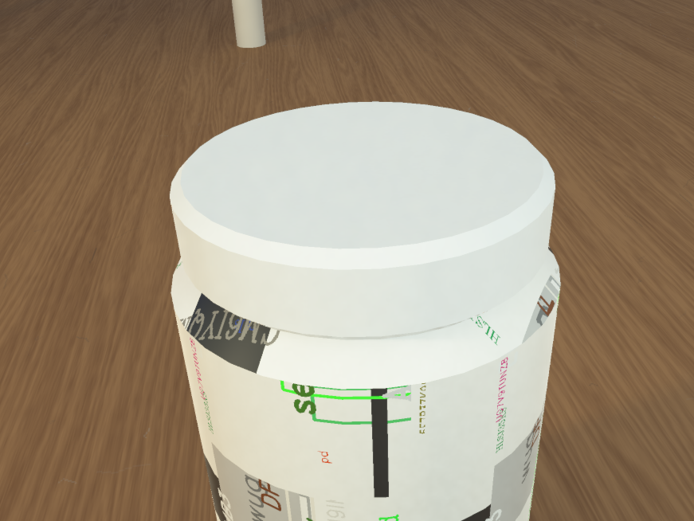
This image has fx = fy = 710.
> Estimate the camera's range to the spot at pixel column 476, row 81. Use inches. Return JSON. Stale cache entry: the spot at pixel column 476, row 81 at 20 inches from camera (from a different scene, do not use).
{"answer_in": 22.5}
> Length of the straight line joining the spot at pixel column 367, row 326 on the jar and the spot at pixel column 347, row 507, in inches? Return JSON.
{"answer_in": 1.3}
